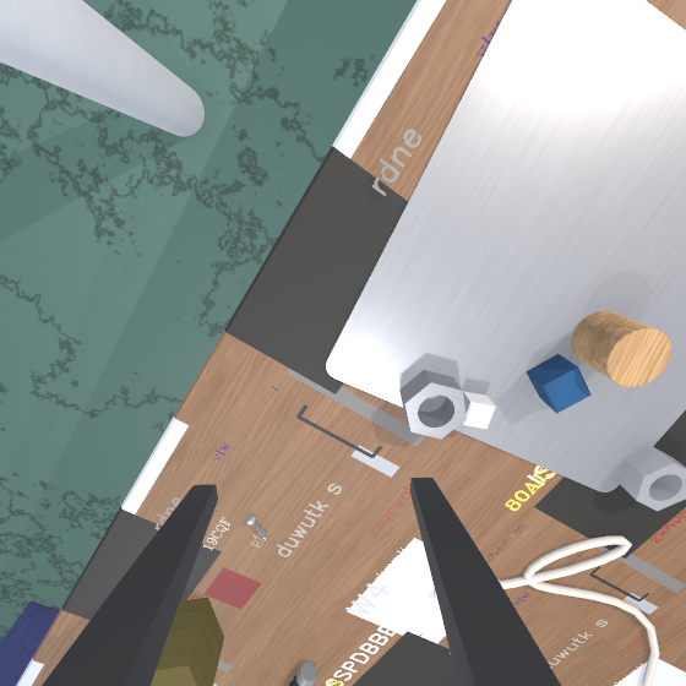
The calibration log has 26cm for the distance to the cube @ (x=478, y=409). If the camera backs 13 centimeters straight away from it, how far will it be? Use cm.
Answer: That comes to 39 centimeters.
